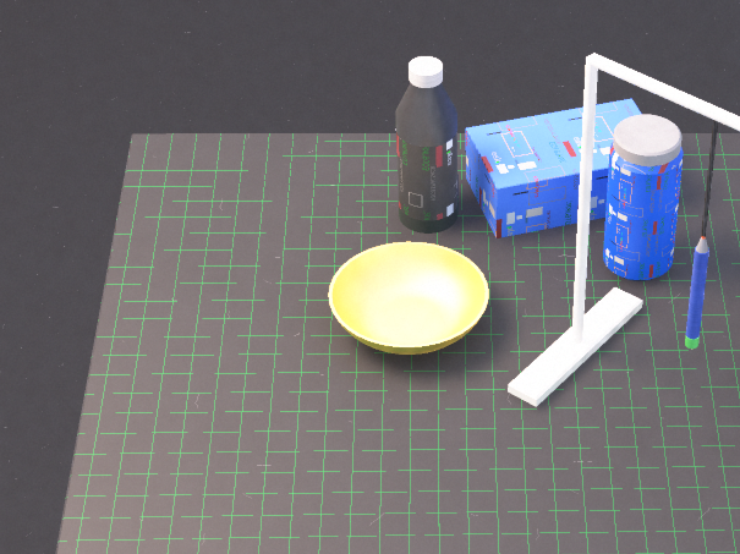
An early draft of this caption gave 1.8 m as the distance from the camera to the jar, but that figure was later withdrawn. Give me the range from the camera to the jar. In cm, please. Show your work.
True span ≈ 15.2 cm
Opposite edges: (638, 280), (648, 115)
Span in pixels = √((648 - 638)² + (280 - 115)²) = 165 px
Focal length ≈ 1930 px
Distance from the camera = focal length × true span / span in pixels = 1930 × 15.2 / 165 = 177.8 cm
